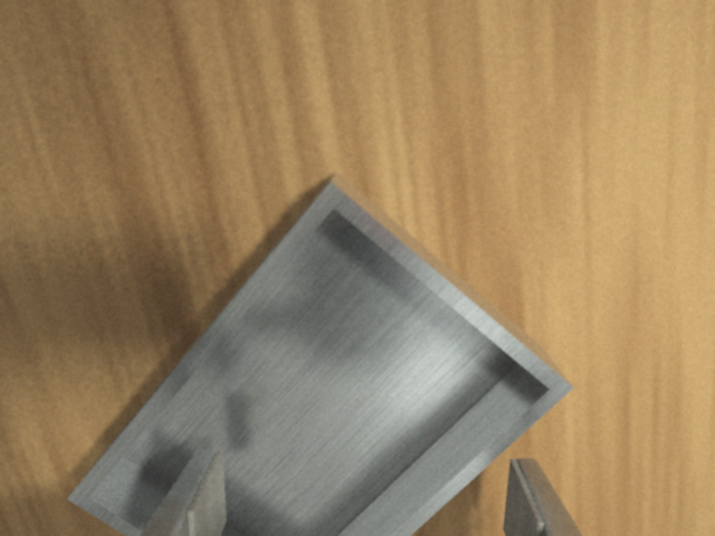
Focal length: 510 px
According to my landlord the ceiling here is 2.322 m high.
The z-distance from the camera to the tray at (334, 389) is 0.121 m.
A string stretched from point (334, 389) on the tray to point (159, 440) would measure 0.046 m.
